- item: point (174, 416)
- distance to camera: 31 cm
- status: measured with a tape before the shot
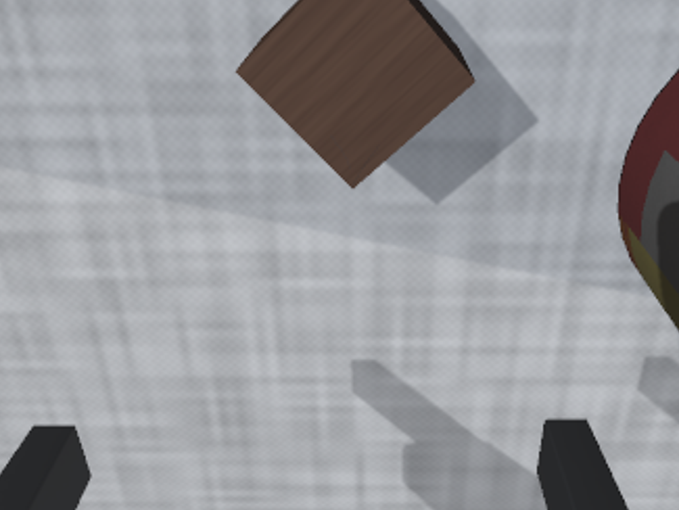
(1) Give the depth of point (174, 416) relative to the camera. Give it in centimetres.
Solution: 31 cm
